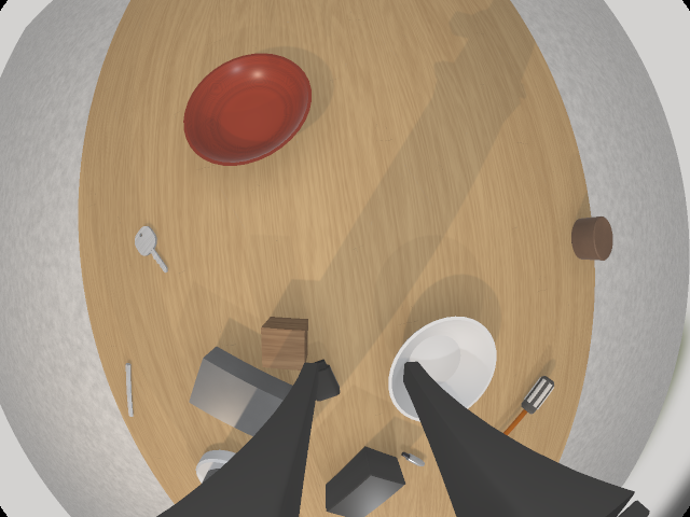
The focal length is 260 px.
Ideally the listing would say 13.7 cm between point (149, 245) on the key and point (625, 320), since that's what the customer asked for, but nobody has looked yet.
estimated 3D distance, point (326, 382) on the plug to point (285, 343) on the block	6.1 cm
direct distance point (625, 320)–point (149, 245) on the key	241.4 cm
